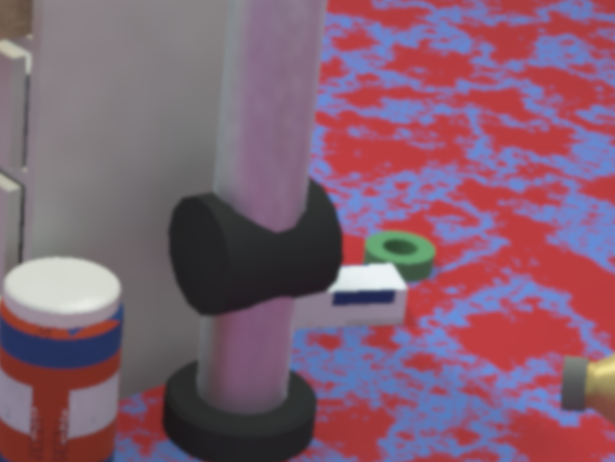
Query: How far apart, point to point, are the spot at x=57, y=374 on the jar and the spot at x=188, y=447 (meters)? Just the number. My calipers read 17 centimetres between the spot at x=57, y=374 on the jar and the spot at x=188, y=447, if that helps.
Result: 0.17
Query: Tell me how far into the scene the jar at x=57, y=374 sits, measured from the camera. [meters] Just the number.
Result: 1.67
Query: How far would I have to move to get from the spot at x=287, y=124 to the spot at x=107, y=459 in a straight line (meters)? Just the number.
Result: 0.32
